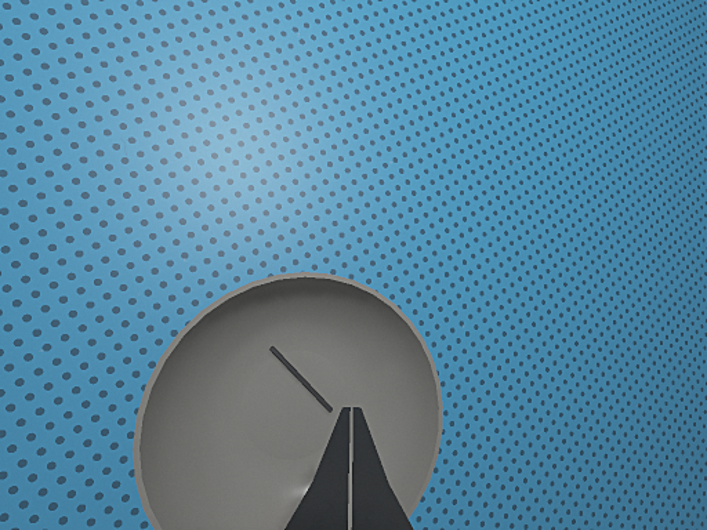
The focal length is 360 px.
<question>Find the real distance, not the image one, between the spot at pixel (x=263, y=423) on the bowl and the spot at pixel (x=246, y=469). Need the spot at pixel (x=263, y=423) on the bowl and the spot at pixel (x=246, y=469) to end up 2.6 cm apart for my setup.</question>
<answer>about 2.9 cm</answer>
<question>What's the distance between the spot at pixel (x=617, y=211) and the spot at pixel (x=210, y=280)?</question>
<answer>about 38.1 cm</answer>
